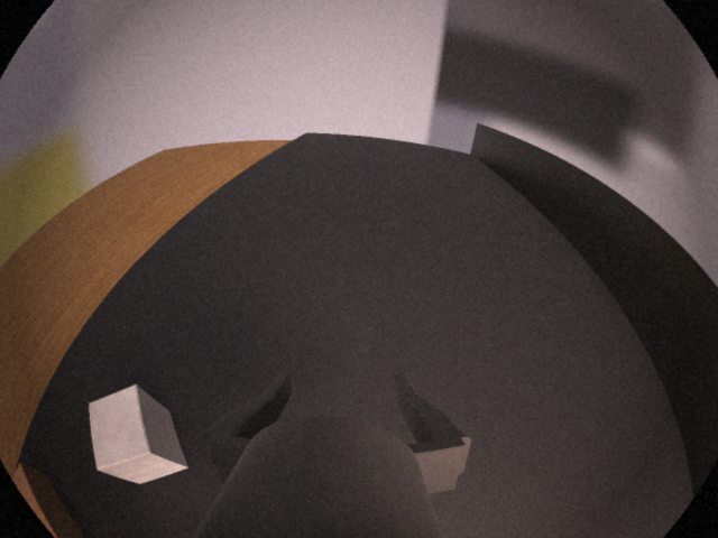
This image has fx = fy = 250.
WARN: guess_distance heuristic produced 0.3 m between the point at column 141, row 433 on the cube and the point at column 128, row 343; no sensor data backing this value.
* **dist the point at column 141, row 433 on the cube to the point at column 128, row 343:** 0.16 m
